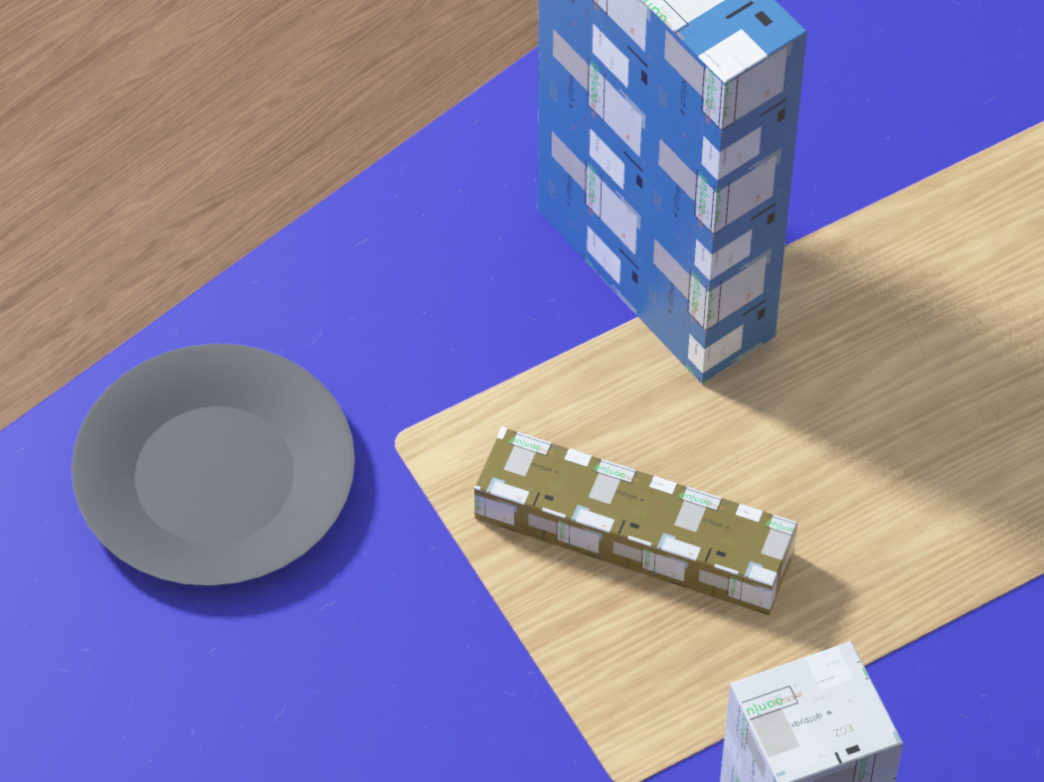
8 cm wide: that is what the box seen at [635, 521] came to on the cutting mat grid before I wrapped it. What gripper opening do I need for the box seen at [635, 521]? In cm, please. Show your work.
True size ≈ 8.0 cm (given)
So the width is 8.0 cm.
